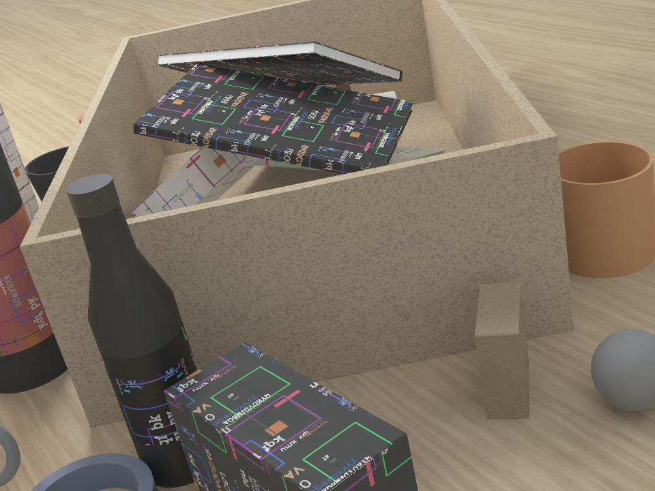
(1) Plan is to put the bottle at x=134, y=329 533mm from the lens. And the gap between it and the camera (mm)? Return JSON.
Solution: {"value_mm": 621}
